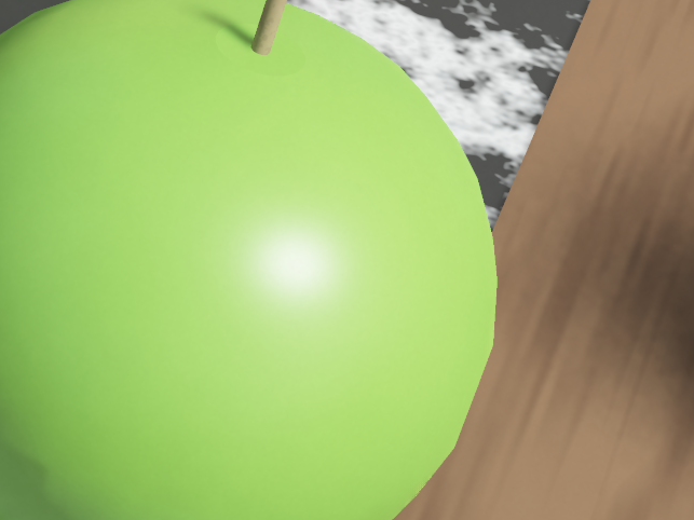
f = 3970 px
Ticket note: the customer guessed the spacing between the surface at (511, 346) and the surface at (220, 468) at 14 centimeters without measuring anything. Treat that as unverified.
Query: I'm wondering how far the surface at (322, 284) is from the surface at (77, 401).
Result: ~3.3 centimeters.
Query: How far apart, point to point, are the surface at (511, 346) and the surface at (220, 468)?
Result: ~12 centimeters.
